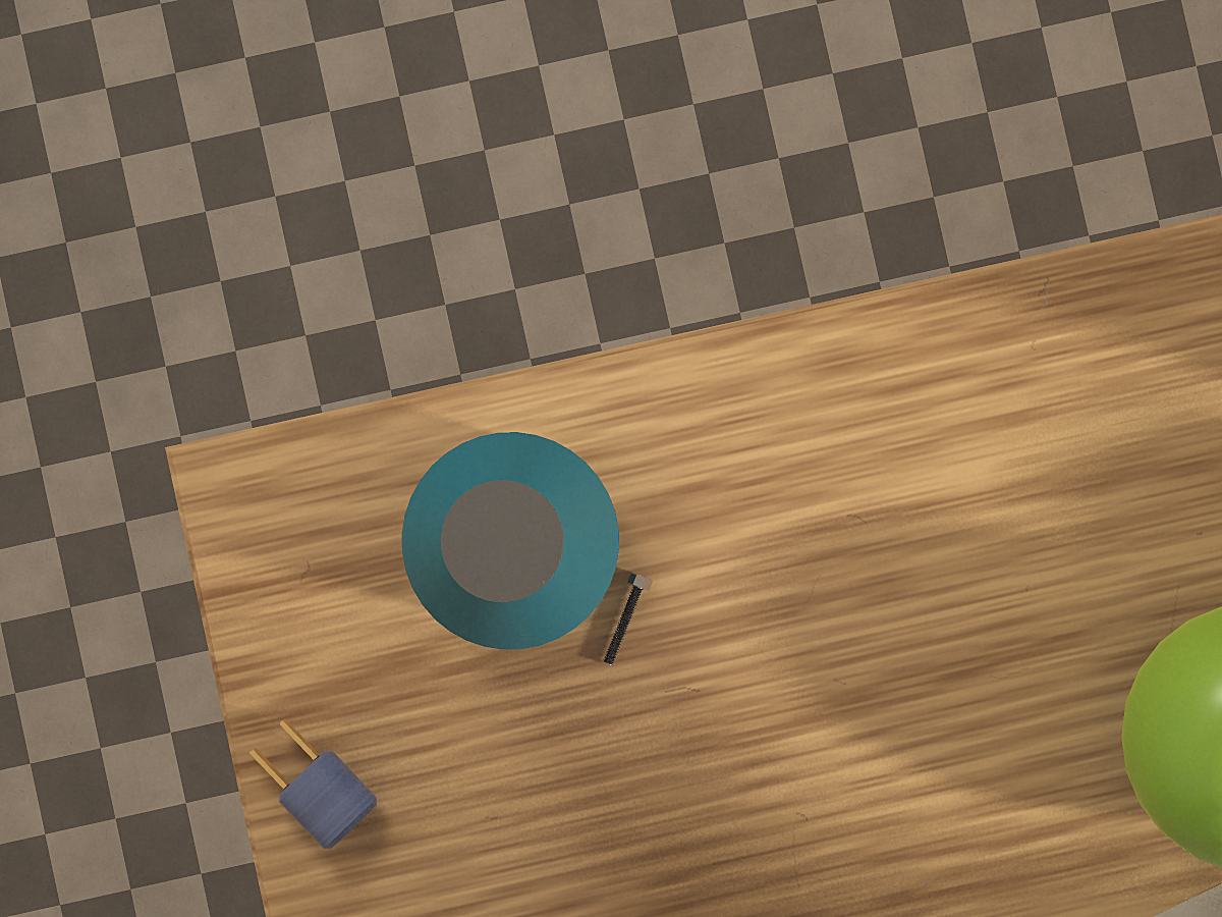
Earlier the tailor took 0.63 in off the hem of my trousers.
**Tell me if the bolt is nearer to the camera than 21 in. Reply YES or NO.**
NO.

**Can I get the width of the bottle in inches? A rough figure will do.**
I'd put it at 2 in.

